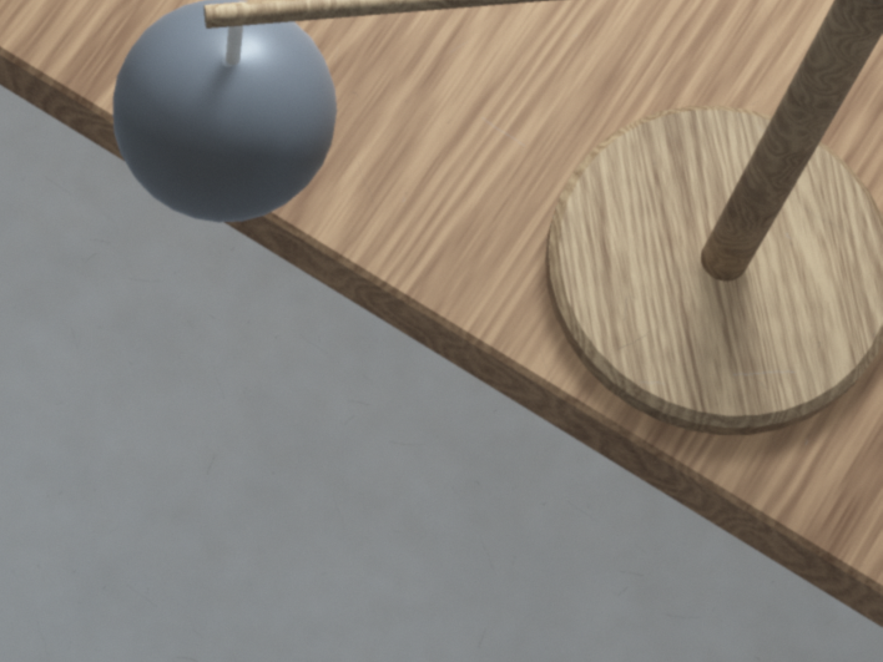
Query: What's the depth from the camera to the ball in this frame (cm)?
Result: 70.9
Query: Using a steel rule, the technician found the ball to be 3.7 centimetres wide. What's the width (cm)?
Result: 3.7
